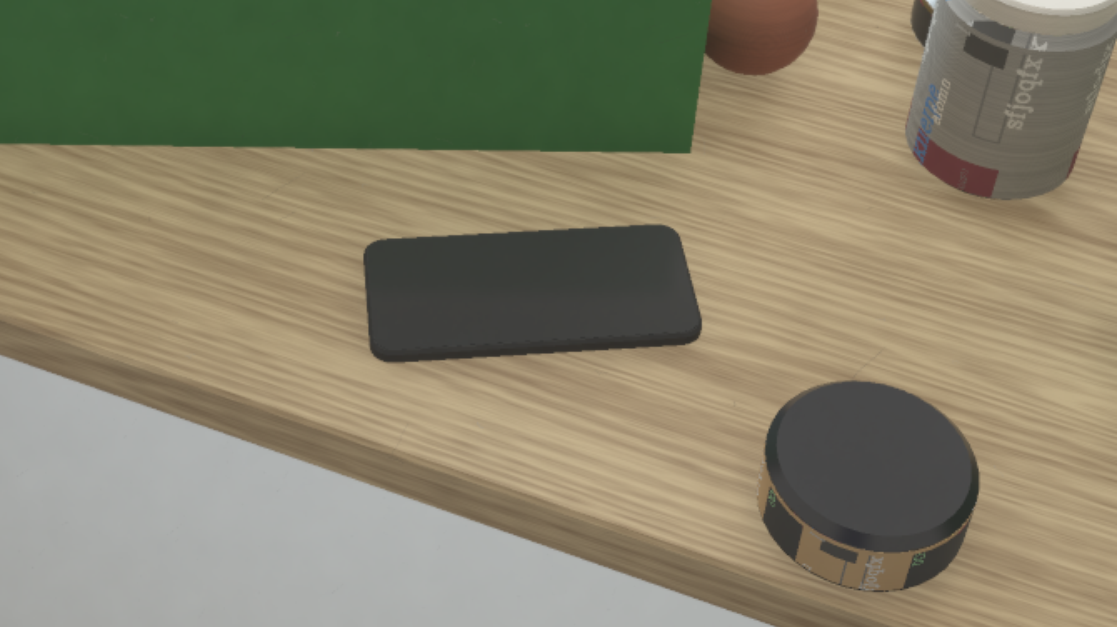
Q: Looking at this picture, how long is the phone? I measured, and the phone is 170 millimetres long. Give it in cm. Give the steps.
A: True size = 17.0 cm (your figure)
There's nothing to calculate: the length is 17.0 cm.
